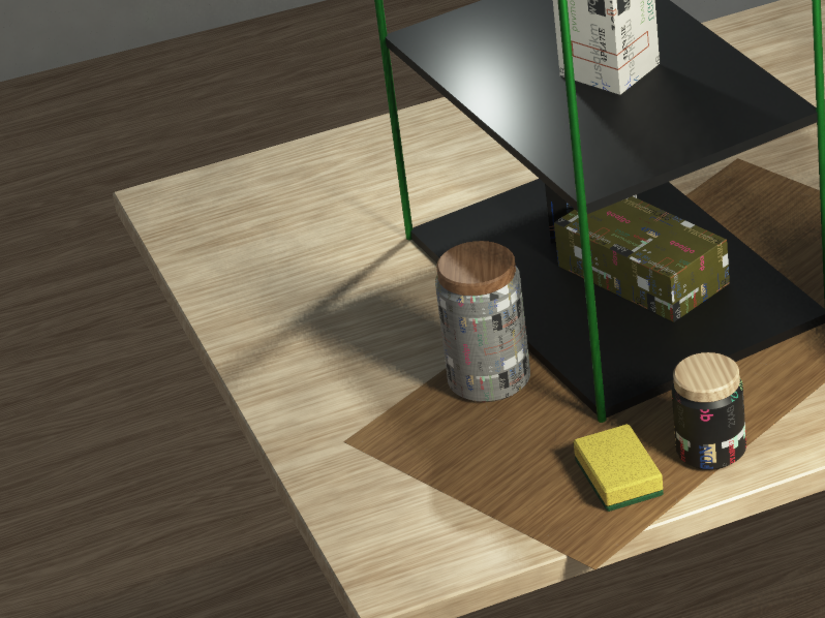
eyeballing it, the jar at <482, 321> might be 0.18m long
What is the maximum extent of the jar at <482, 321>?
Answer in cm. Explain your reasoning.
Depth ≈ 302.6 cm
Opposite edges: (472, 242), (492, 401)
Apparent size = sqrt((492 - 472)^2 + (401 - 242)^2) = 160 px
Focal length ≈ 3040 px
Physical size = depth * apparent size / focal length = 302.6 * 160 / 3040 = 15.9 cm
